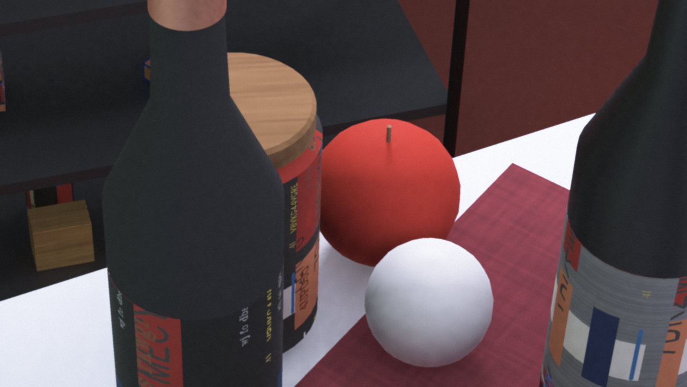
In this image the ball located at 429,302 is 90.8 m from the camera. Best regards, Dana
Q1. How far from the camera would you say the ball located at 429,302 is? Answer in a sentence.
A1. About 90.8 cm, going by the photo. Is 90.8 m a typo?

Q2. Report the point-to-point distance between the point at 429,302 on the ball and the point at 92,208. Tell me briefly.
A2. 150.7 cm

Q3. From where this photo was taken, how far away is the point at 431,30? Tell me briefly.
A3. 268.6 cm.

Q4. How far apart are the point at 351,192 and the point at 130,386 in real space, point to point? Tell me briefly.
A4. 19.2 cm

